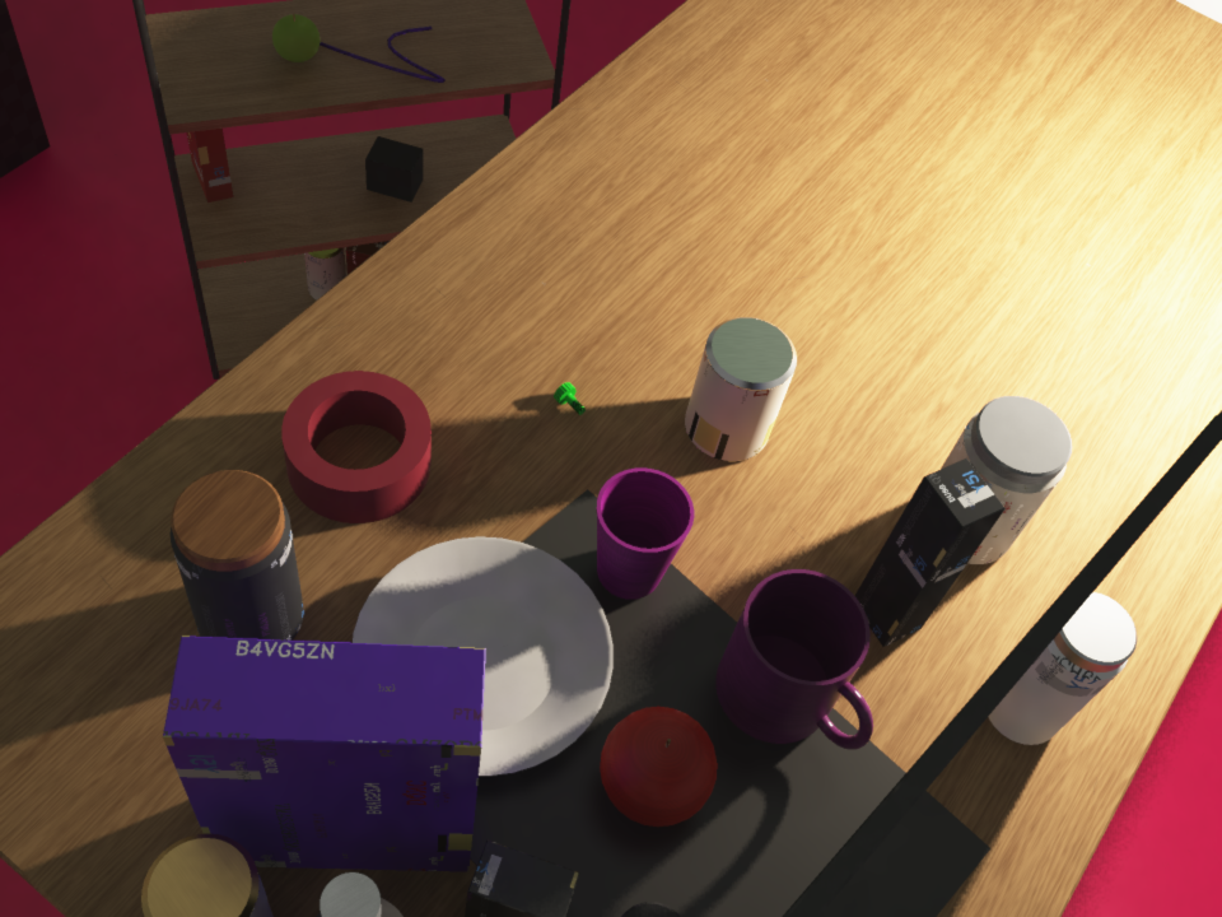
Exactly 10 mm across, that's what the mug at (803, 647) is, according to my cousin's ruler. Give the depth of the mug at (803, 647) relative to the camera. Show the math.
10 mm can't be right, so I'll go by the picture.
Real size ≈ 10.1 cm
Edge pixels: (721, 659), (862, 659)
Size in the image = 862 - 721 = 141 px
Focal length ≈ 1320 px
Depth = focal length · real size / size in the image = 1320 · 10.1 / 141 = 94.6 cm
